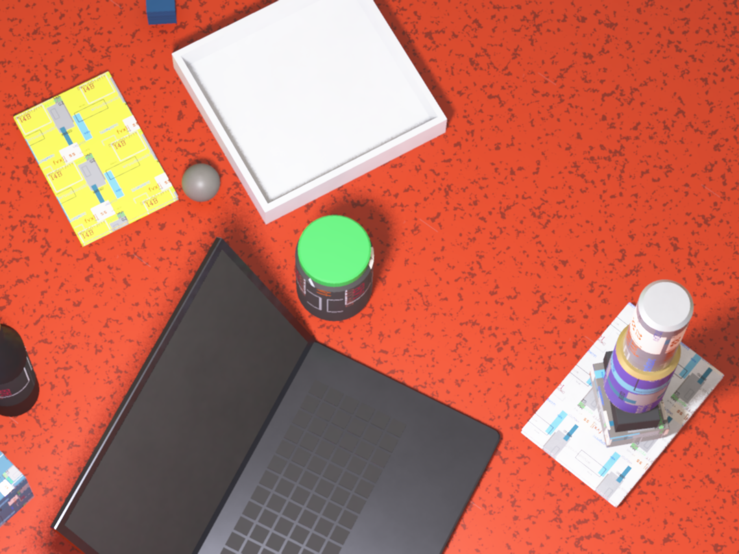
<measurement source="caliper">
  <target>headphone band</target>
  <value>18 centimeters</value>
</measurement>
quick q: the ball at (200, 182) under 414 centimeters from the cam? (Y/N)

Y.

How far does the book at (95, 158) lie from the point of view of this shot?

265 centimeters.

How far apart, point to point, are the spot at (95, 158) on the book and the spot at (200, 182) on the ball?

13 centimeters.

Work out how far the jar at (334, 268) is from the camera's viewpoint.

249 centimeters.

